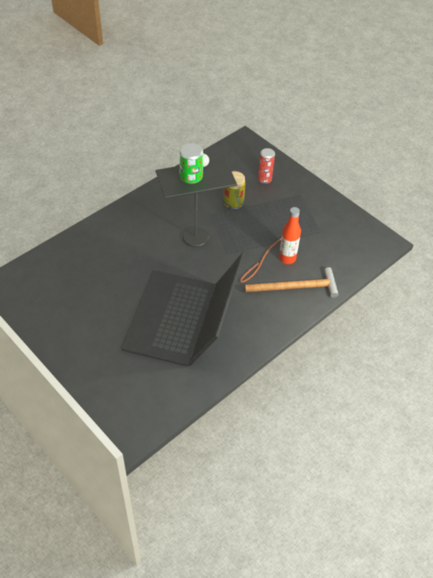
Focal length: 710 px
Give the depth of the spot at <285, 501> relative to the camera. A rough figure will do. 270 cm
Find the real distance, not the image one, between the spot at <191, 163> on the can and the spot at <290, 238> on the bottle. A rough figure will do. 42 cm
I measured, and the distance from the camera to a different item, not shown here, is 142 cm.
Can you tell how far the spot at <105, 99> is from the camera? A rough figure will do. 418 cm
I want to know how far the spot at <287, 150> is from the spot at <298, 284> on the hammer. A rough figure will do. 174 cm
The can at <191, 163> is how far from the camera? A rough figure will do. 221 cm
